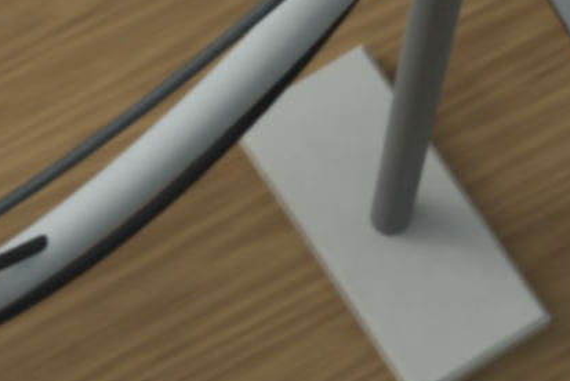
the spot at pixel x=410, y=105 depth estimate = 0.775 m
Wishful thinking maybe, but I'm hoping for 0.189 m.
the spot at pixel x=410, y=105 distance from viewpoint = 0.775 m
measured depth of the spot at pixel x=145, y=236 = 0.909 m
